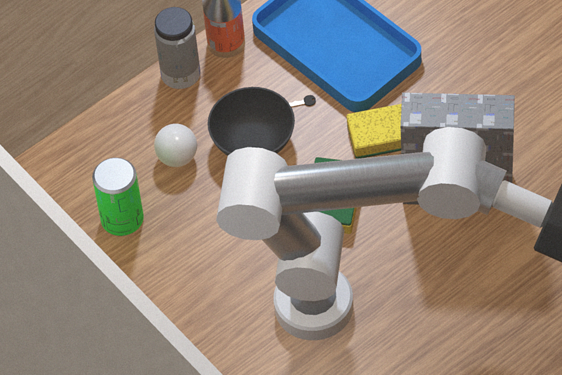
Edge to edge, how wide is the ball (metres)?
0.07
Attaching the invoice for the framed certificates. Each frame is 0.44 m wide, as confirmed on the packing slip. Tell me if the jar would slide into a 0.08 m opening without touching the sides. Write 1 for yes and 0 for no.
1
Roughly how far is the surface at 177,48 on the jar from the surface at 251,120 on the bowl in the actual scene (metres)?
0.17
